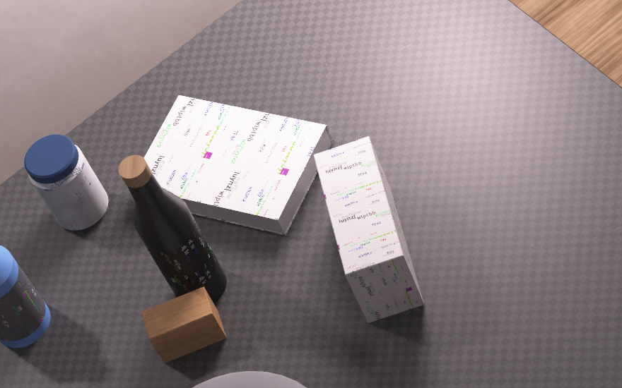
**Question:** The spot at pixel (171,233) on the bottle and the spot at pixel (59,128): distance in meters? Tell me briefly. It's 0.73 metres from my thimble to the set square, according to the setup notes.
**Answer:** Straight line: 0.7 metres.

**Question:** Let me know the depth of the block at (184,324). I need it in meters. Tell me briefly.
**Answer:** It's 2.24 metres away.

